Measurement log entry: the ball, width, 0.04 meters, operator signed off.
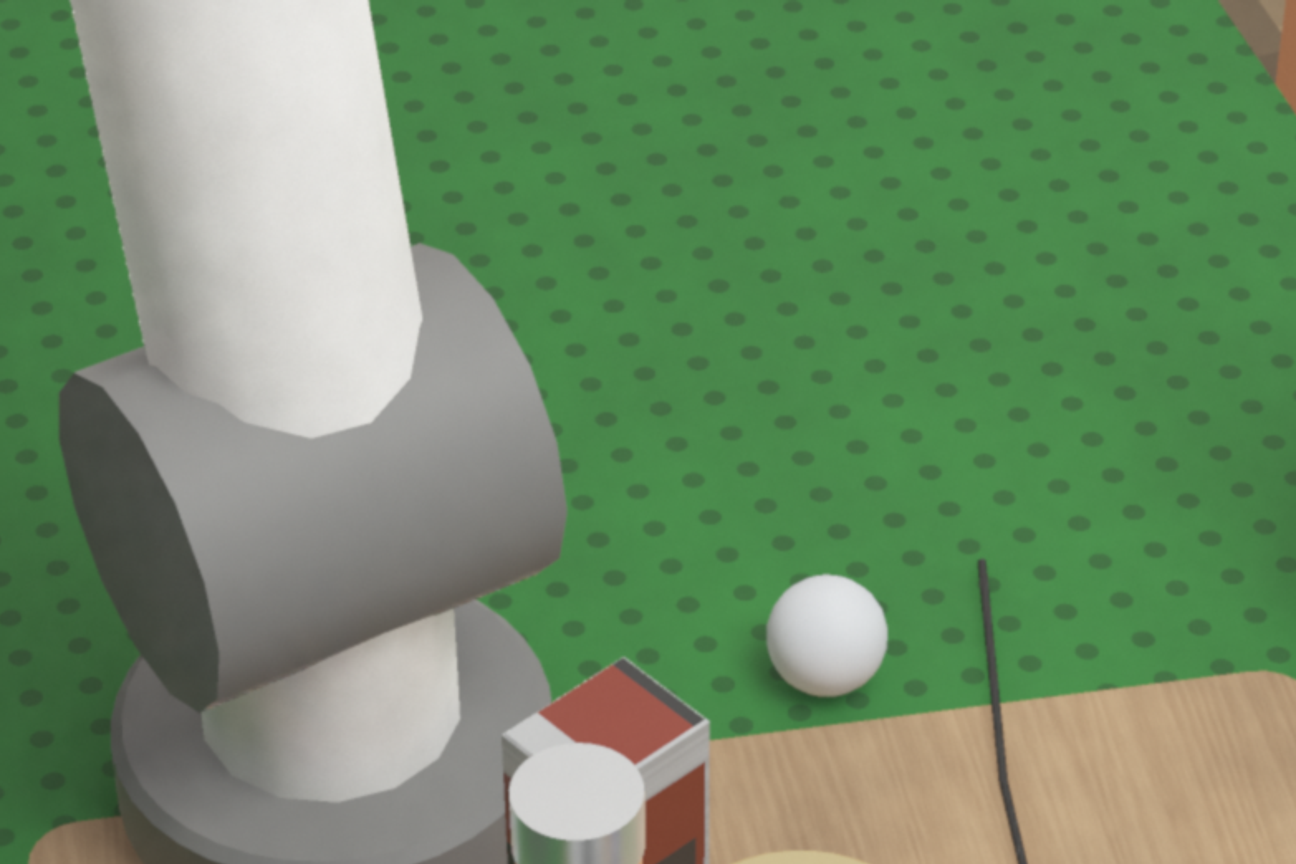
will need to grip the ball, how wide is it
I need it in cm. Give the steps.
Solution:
True span ≈ 4.0 cm (given)
So the width is 4.0 cm.
